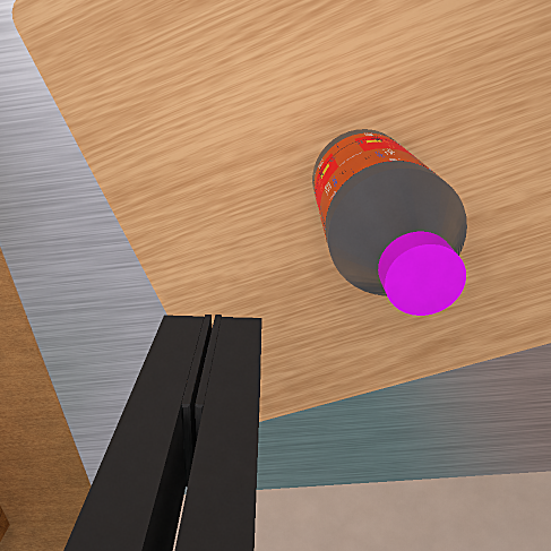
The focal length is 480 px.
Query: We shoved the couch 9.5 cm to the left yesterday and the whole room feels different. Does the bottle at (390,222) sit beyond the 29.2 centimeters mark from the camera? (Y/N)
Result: N
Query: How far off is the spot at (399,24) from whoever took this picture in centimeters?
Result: I'd estimate 27.7 centimeters.
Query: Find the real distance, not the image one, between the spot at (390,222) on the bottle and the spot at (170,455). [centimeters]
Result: 13.9 centimeters
